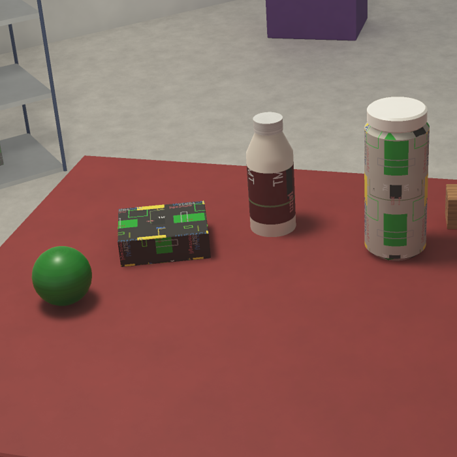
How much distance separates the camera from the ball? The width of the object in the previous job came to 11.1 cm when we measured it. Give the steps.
Actual size ≈ 5.4 cm
Opposite edges: (35, 288), (88, 262)
Apparent size = sqrt((88 - 35)^2 + (288 - 262)^2) = 59 px
Focal length ≈ 1030 px
Distance = focal length * actual size / apparent size = 1030 * 5.4 / 59 = 94.3 cm
